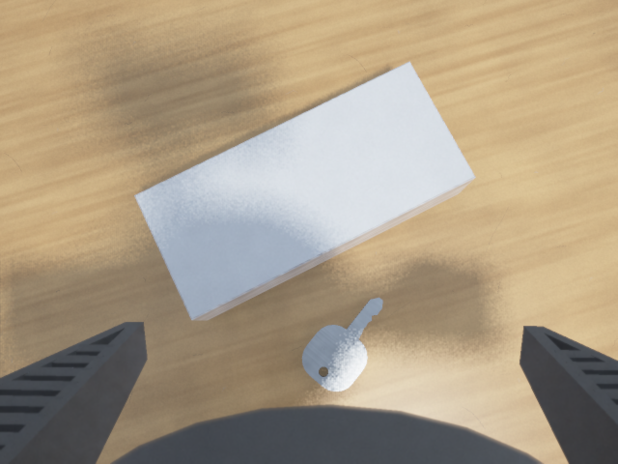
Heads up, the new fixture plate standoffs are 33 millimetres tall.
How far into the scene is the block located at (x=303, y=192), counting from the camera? 211 millimetres.
